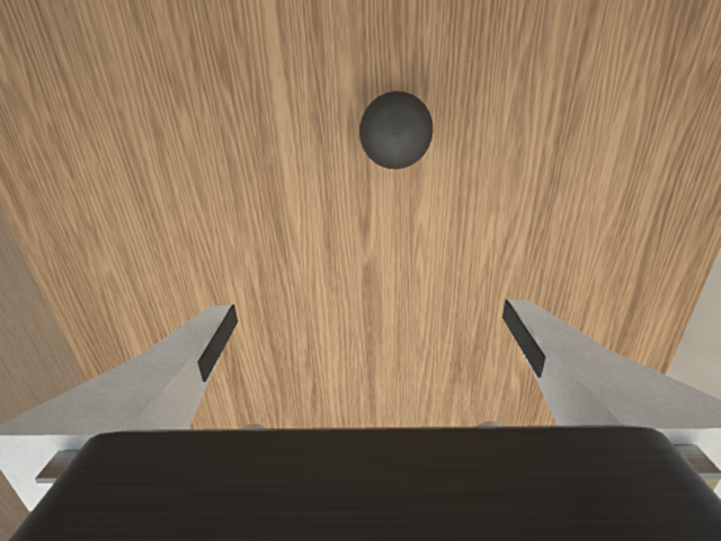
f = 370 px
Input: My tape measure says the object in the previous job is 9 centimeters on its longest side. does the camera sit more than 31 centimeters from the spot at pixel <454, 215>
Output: Nope.
